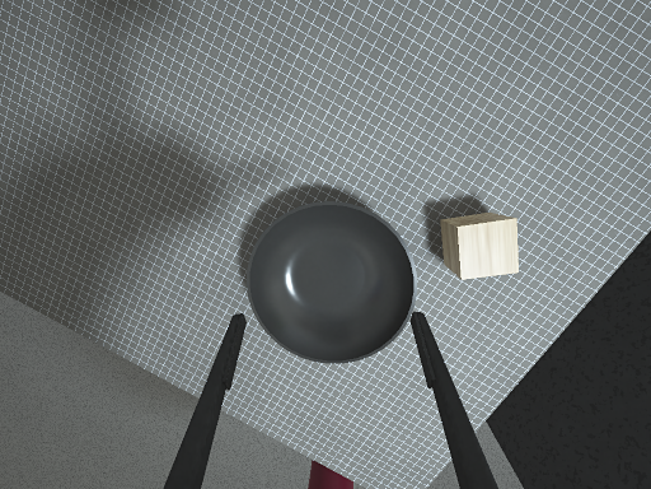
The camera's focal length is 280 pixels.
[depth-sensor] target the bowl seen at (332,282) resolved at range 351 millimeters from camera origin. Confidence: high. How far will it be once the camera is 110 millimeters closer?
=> 241 millimeters.
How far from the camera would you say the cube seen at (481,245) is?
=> Around 277 millimeters.
